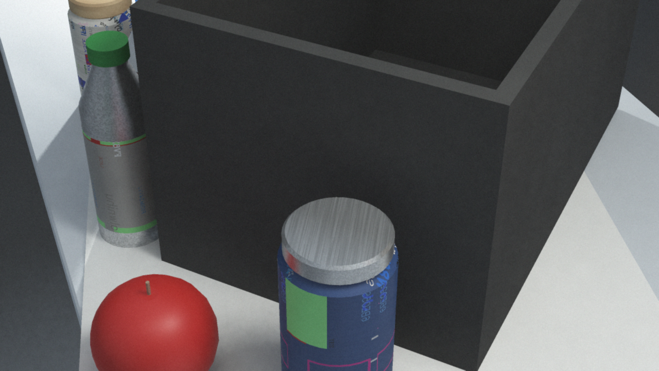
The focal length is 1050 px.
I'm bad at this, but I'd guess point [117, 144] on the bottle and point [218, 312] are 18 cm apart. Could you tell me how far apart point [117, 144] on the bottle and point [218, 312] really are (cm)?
Approx. 14.4 cm.
